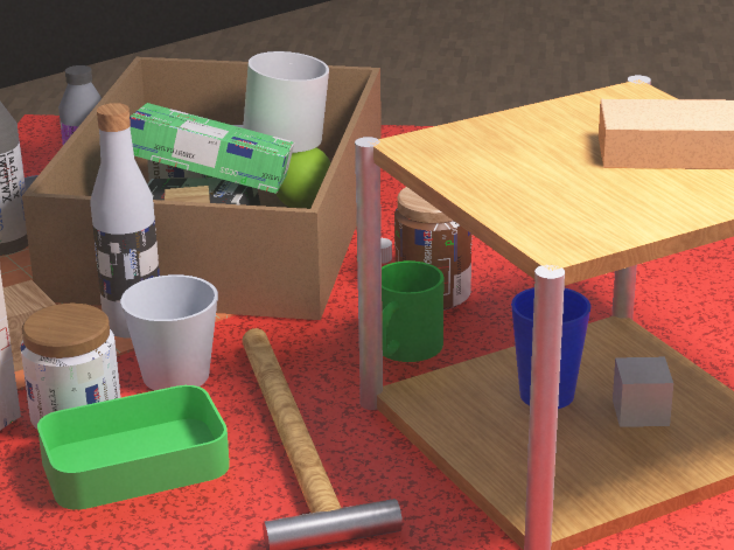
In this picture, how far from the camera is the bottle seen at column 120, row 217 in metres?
Close to 1.53 meters.

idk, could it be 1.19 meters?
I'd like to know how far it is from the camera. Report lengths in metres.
Somewhere near 1.53 meters.

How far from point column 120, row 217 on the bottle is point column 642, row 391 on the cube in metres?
Looks like 0.52 meters.

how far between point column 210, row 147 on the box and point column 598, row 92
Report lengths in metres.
Around 0.44 meters, point to point.

